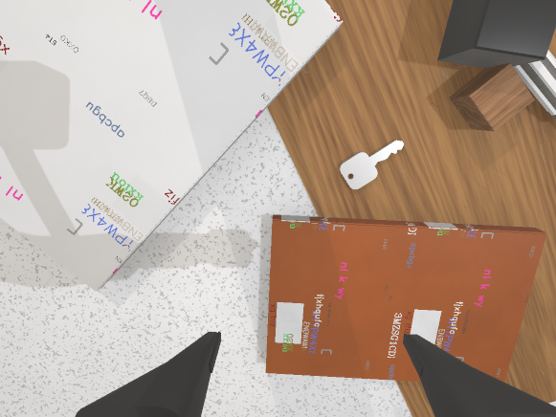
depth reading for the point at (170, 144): 22 centimetres.
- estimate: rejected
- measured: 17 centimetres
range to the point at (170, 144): 17 centimetres.
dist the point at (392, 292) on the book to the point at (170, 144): 15 centimetres.
